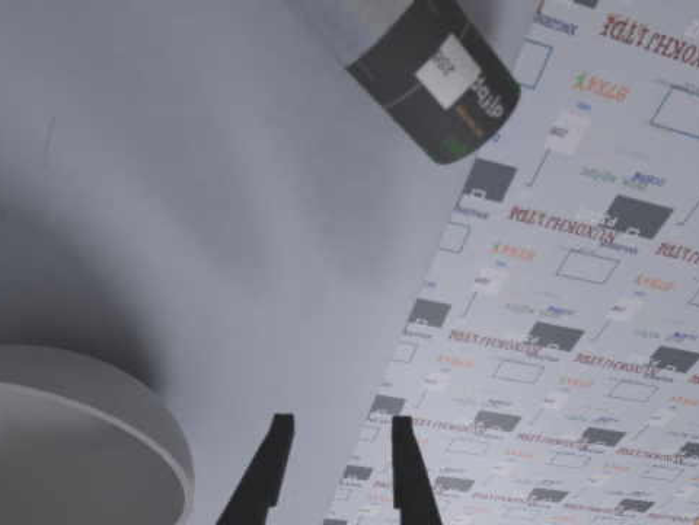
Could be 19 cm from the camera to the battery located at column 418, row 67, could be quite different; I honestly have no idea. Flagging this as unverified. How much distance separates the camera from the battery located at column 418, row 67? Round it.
Approximately 9 cm
